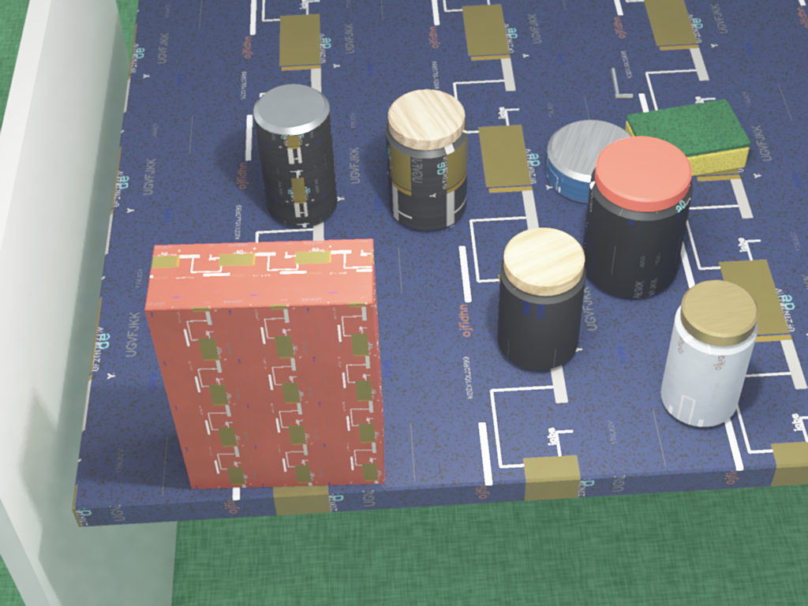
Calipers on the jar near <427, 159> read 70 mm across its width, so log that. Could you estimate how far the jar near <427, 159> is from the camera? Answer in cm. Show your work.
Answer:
Real span ≈ 7.0 cm, as given
Edges: (387, 160), (466, 160)
Span in the image = 466 - 387 = 79 px
Focal length ≈ 1320 px
Depth = focal length * real span / span in the image = 1320 * 7.0 / 79 = 117.0 cm
